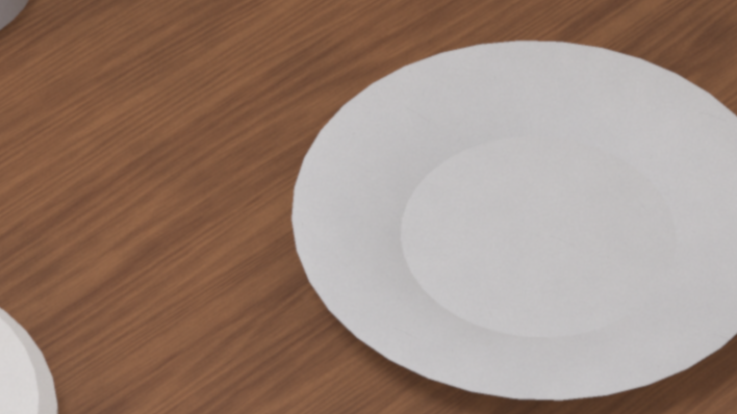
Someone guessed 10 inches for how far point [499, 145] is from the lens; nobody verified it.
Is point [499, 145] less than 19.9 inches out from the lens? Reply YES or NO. NO
